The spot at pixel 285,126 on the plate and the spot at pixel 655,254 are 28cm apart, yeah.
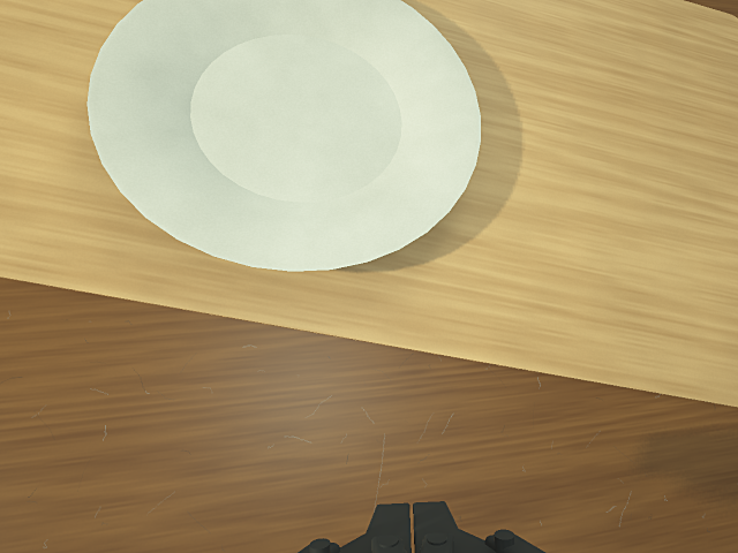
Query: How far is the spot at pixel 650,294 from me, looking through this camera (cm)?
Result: 33.2cm
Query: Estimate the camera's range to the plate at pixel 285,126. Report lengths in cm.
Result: 34cm
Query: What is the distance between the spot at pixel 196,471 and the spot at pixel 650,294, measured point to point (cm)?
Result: 30.9cm
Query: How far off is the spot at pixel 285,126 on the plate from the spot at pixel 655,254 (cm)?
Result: 28cm
